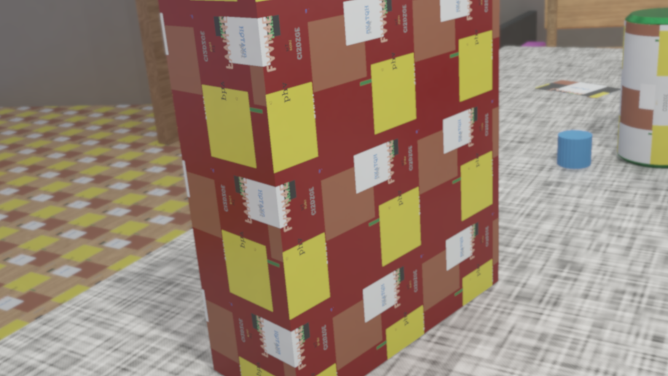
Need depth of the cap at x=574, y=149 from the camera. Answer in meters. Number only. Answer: 0.602
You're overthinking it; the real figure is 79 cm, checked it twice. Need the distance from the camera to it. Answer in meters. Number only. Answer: 0.79
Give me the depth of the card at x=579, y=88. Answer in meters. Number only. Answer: 1.128
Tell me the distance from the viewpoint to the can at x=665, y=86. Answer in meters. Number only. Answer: 0.744
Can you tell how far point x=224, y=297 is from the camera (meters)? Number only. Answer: 0.449
